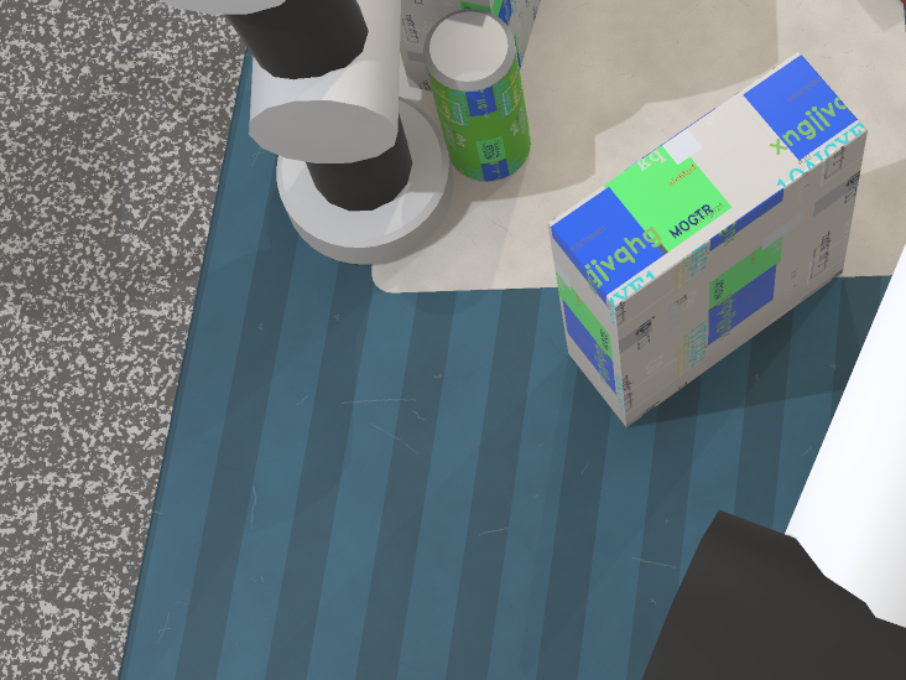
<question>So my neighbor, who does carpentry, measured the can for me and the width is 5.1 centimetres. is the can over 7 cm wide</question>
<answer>no</answer>
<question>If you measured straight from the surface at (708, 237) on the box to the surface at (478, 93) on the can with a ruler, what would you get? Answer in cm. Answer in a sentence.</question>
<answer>Taking depth into account, the surface at (708, 237) on the box and the surface at (478, 93) on the can are 19.3 cm apart.</answer>
